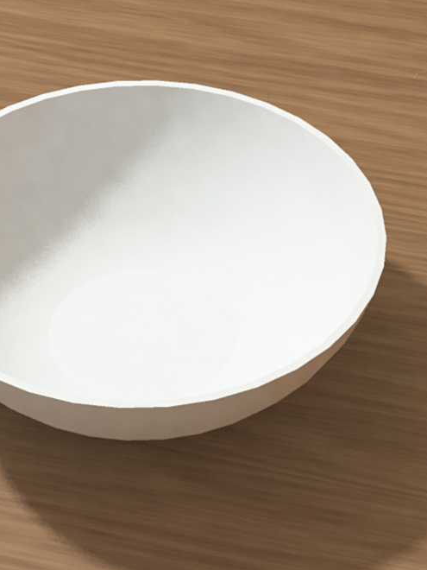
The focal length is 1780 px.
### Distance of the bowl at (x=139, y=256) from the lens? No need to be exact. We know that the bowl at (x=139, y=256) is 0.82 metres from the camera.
0.82 metres

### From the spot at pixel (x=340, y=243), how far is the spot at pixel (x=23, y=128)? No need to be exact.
0.15 metres

